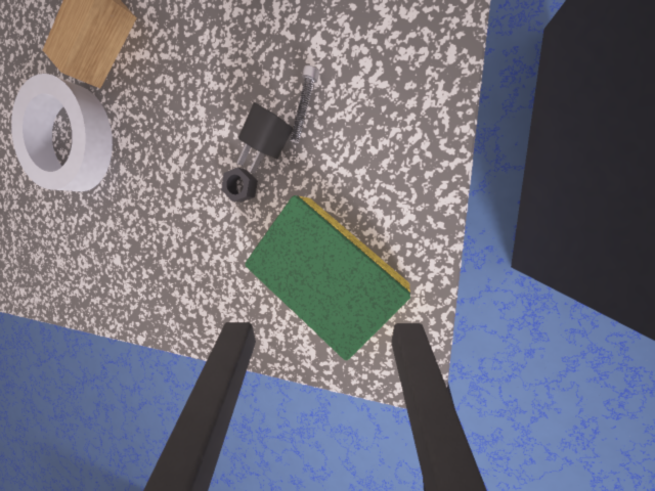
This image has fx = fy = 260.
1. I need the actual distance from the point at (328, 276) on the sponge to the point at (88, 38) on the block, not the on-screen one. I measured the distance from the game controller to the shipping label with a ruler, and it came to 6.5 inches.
about 11.9 inches
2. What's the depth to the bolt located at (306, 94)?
about 7.8 inches
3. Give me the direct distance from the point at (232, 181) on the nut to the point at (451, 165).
about 7 inches
